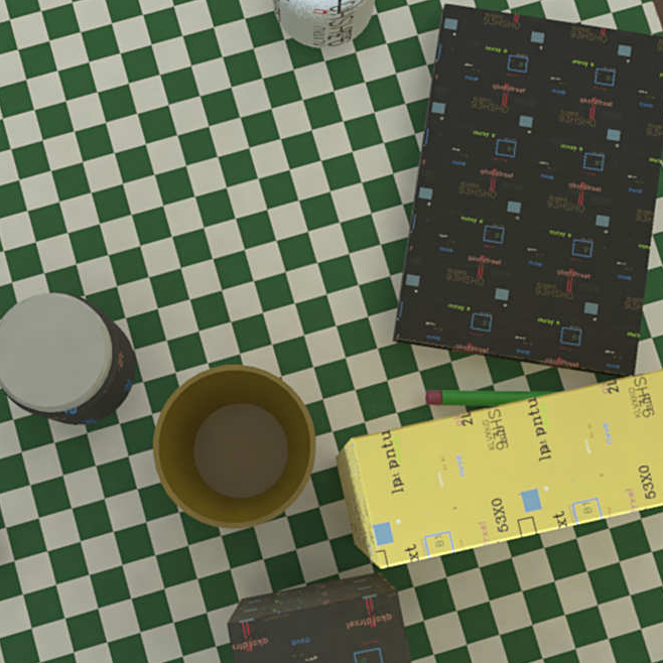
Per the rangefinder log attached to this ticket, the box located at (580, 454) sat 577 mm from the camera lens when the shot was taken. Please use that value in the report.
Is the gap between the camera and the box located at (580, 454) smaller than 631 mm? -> Yes
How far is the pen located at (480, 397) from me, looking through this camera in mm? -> 859 mm
